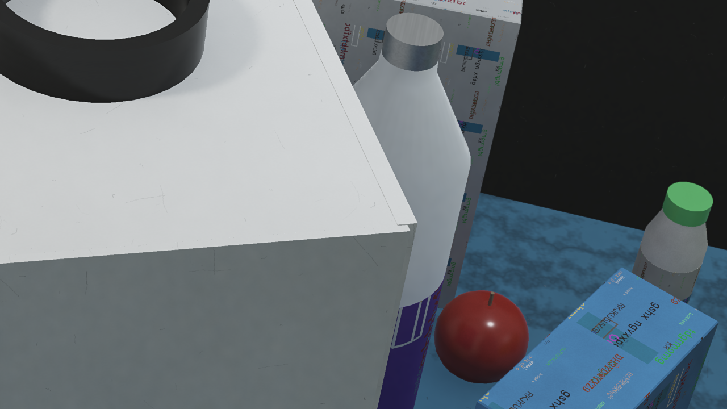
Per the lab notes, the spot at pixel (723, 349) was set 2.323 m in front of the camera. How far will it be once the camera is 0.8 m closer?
1.523 m
